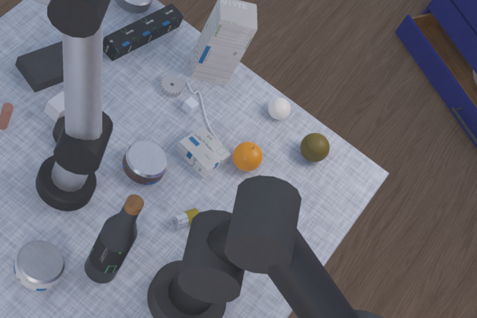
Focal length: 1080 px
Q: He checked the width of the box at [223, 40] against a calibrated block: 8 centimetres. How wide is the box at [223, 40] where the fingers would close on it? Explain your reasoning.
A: Real span = 8.0 cm (as stated)
No estimate is needed, so the answer is 8.0 cm.
